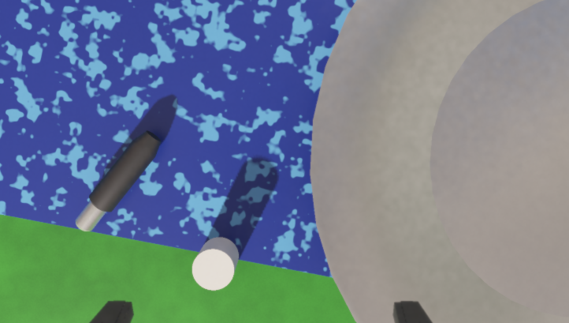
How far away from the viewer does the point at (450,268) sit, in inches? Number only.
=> 9.5
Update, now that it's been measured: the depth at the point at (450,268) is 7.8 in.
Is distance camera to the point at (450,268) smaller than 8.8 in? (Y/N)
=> Y.
